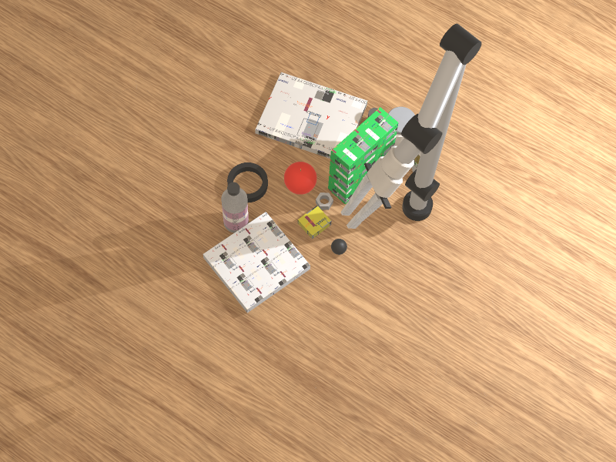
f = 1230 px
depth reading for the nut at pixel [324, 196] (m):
3.1
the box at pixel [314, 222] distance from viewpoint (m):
3.1
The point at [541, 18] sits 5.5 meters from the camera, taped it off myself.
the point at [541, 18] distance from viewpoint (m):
5.5
